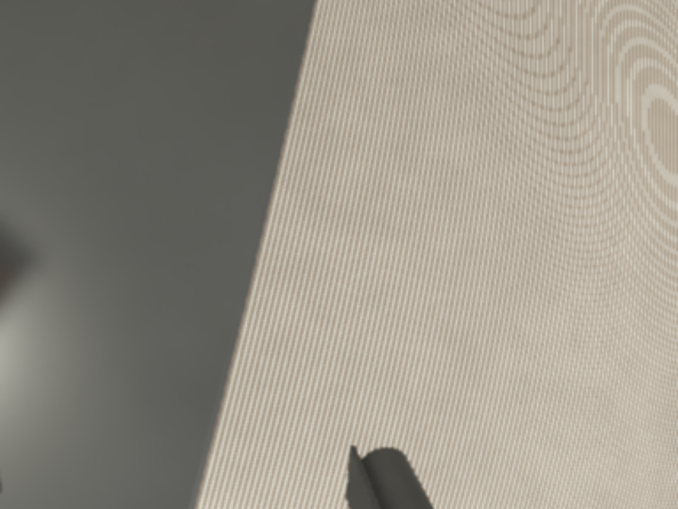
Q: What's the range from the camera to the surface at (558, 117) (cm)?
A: 95.2 centimeters
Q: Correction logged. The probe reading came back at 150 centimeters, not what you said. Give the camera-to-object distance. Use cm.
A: 150 centimeters
